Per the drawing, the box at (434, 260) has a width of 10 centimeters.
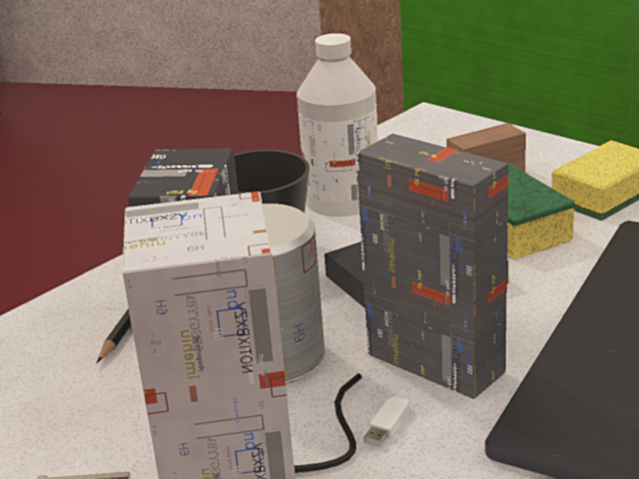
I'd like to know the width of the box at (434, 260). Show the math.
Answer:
True span = 10.0 cm (from the question)
No estimate is needed, so the answer is 10.0 cm.
